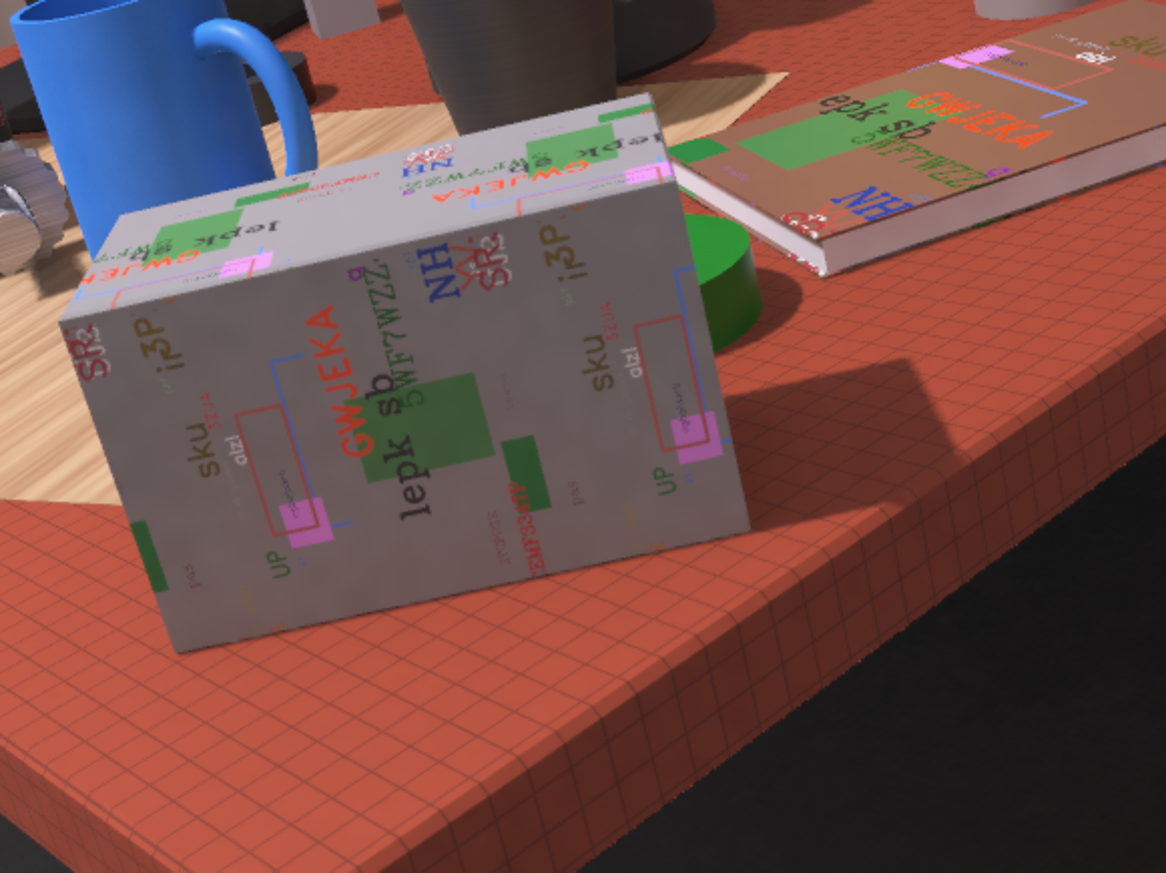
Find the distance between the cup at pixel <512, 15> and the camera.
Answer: 658 millimeters
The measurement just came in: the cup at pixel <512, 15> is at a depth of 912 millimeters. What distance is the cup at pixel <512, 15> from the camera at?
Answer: 912 millimeters
